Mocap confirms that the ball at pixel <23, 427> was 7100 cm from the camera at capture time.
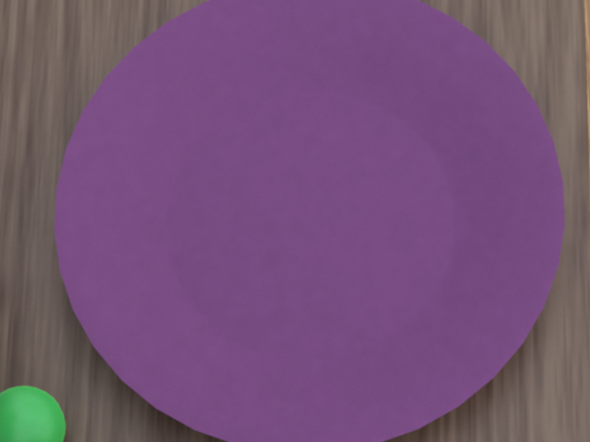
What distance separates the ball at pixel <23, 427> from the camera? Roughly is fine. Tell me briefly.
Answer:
About 108 cm, going by the photo. Is 7100 cm a typo?
